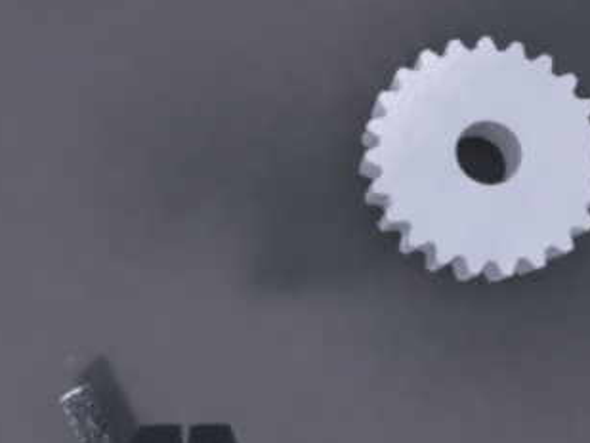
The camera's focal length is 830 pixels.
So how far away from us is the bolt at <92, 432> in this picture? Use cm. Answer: ~14.2 centimeters
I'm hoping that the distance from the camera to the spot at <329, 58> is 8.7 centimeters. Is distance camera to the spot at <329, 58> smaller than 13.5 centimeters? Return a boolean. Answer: false
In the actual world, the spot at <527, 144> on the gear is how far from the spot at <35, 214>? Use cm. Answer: ~9.2 centimeters
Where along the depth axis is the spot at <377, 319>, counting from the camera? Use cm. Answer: ~15.5 centimeters
